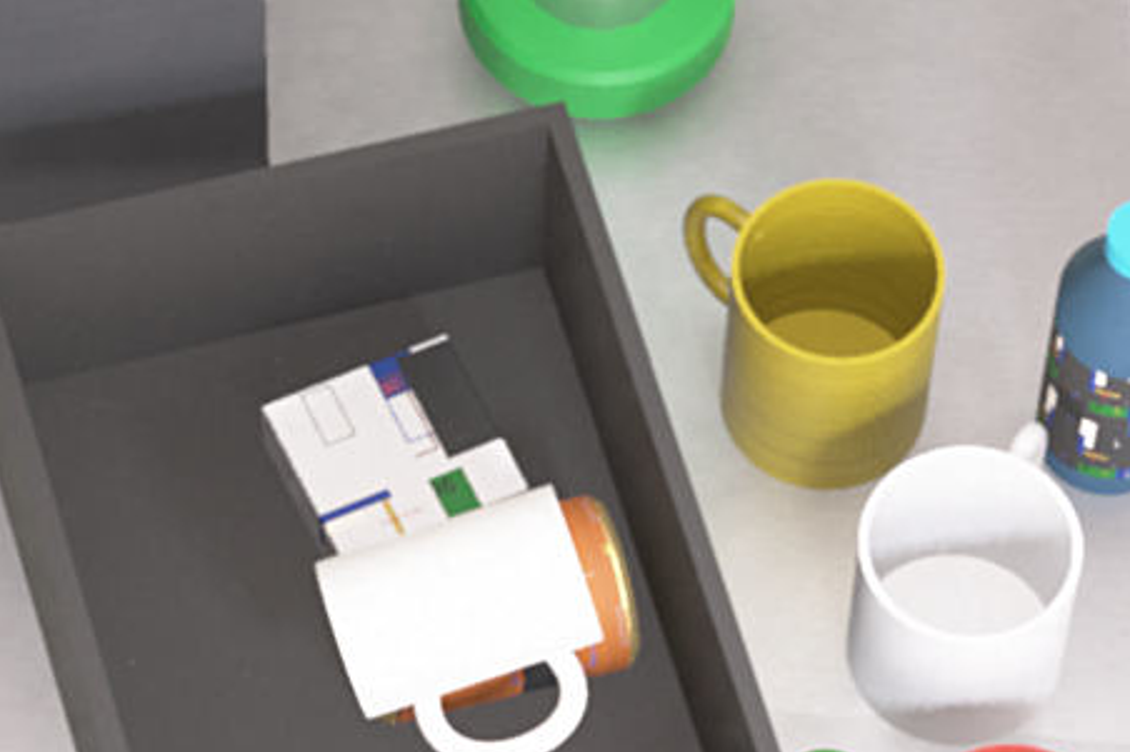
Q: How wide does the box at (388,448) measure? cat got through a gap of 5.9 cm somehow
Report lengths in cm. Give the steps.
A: Distance ≈ 296.9 cm
Endpoints: (291, 490), (486, 413)
Size in the image = √((486 − 291)² + (490 − 413)²) = 210 px
Focal length ≈ 7070 px
Physical size = distance × size in the image / focal length = 296.9 × 210 / 7070 = 8.8 cm
